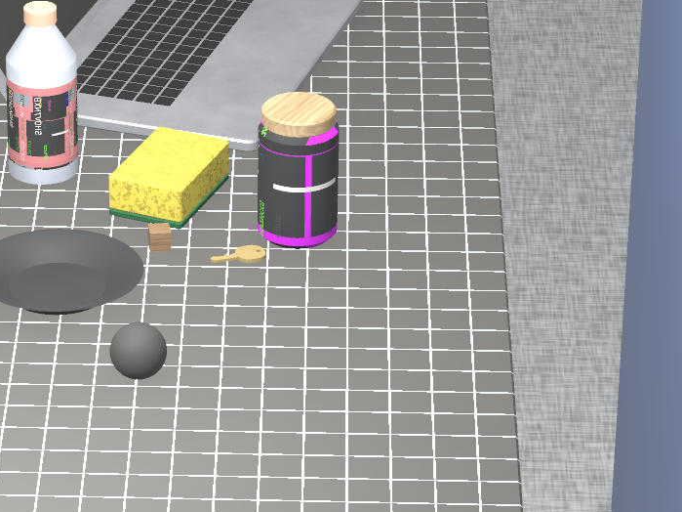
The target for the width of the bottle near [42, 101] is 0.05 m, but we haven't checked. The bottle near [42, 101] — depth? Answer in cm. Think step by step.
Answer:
Real span: about 6.3 cm
Edges: (7, 93), (76, 92)
Span in pixels = sqrt((76 - 7)^2 + (93 - 92)^2) = 69 px
Focal length: about 3940 px
Depth = focal length * real span / span in pixels = 3940 * 6.3 / 69 = 359.7 cm
